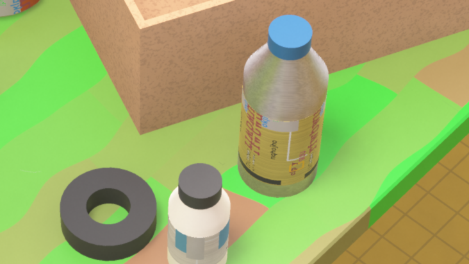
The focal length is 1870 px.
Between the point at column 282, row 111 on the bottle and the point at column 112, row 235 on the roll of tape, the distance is 0.15 meters.
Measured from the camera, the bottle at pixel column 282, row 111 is 1.3 meters away.
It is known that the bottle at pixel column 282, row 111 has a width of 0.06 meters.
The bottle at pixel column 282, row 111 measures 0.06 meters across.
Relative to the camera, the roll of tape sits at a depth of 1.37 meters.
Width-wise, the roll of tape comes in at 0.07 meters.
